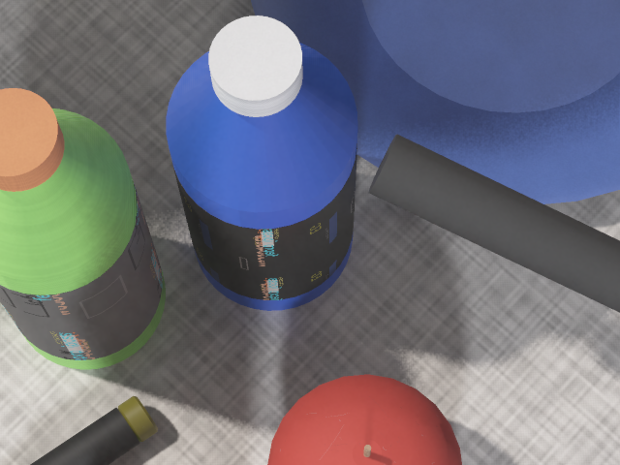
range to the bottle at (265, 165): 521 mm
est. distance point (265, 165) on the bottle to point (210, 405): 147 mm
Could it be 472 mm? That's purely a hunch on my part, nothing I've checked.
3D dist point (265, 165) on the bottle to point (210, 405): 147 mm
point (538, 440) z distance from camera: 625 mm
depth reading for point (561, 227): 513 mm
